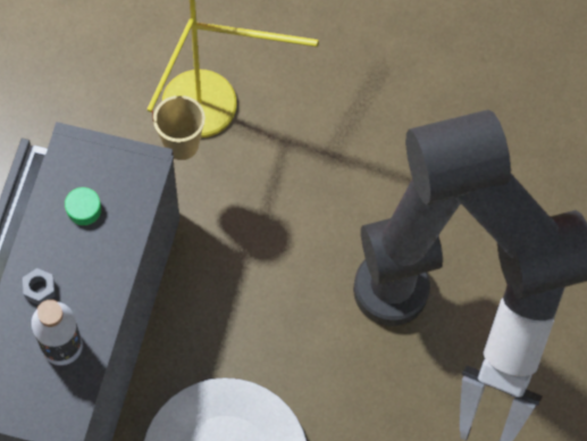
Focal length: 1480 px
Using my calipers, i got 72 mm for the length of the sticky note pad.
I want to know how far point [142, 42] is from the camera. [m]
2.32 m
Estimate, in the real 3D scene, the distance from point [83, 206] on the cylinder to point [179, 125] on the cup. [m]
0.2 m
